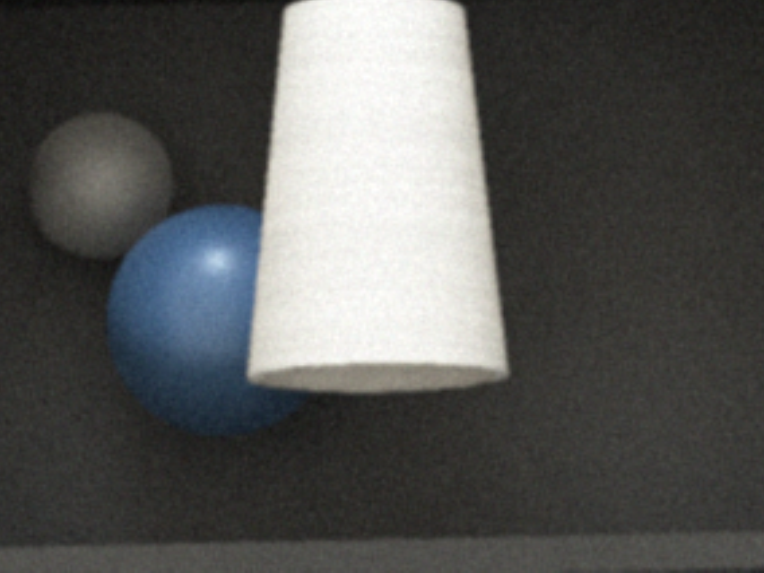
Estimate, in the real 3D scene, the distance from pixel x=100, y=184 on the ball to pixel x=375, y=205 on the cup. 0.11 m
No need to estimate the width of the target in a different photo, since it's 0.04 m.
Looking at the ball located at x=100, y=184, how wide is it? 0.04 m
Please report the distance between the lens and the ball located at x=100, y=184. 1.32 m
